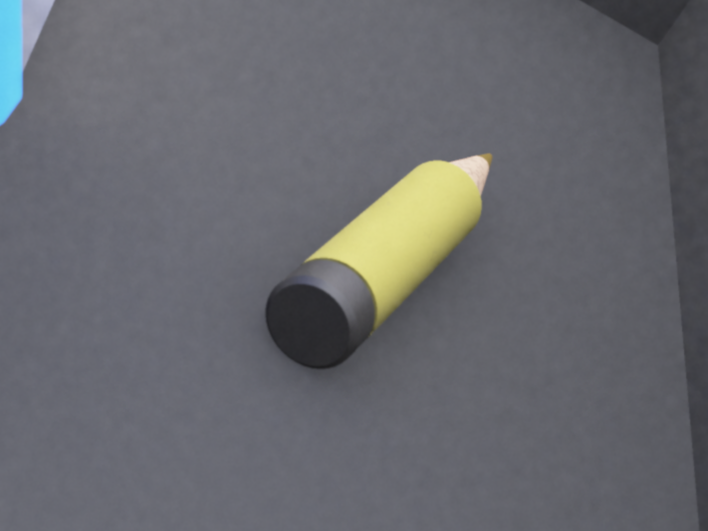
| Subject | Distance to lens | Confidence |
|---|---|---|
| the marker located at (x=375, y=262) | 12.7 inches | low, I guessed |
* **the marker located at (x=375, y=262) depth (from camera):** 9.6 inches.
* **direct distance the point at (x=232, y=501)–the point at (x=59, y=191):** 2.5 inches.
